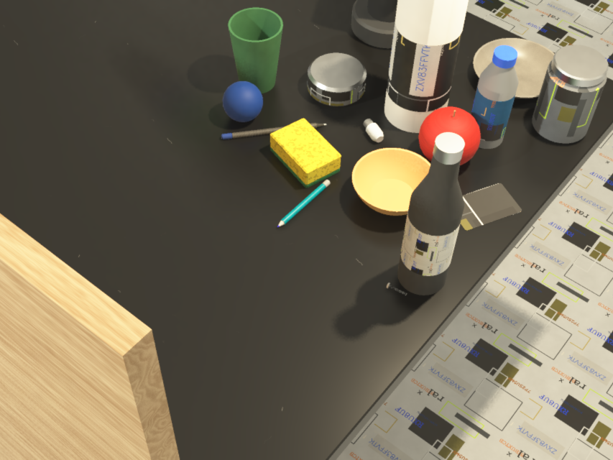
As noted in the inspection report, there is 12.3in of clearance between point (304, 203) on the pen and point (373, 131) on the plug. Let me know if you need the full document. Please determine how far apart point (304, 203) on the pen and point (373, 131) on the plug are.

12.3in

